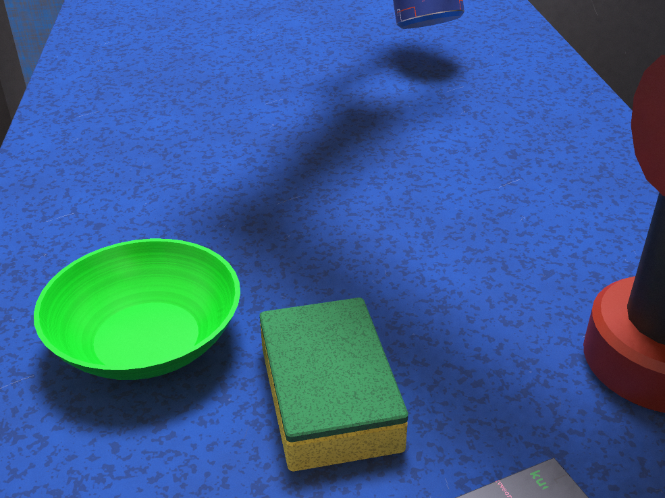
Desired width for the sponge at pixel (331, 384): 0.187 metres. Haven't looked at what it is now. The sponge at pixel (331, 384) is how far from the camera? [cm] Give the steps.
Real size ≈ 6.4 cm
Edges: (272, 394), (390, 369)
Apparent size = √((390 − 272)² + (394 − 369)²) = 121 px
Focal length ≈ 790 px
Depth = focal length × real size / apparent size = 790 × 6.4 / 121 = 41.8 cm
